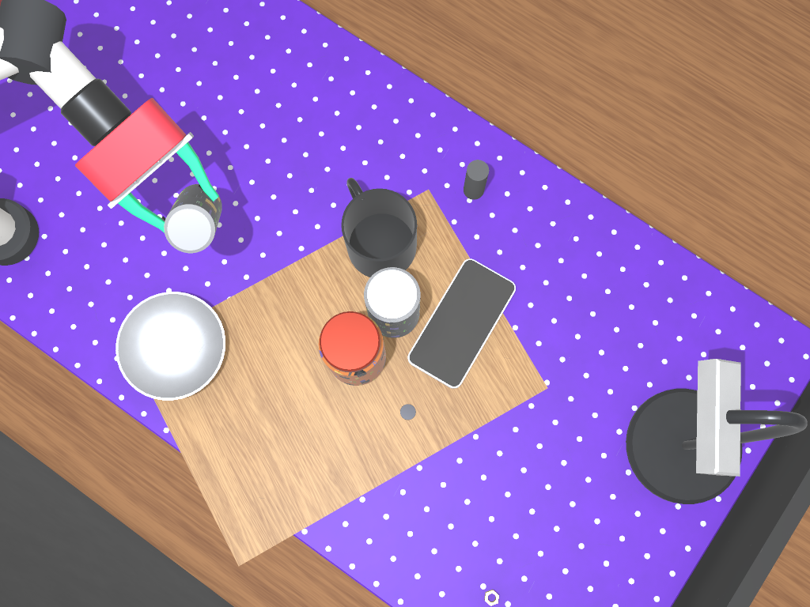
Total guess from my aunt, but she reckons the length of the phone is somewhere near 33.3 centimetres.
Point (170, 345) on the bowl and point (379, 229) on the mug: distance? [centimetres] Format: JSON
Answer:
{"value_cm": 30.9}
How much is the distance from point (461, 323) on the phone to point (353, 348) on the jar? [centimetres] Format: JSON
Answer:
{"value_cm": 18.9}
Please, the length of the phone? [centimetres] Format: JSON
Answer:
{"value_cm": 15.9}
